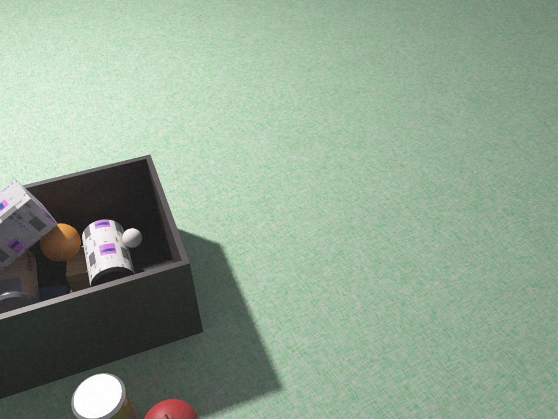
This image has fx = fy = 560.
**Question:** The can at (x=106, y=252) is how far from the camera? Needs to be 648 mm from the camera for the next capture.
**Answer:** 842 mm

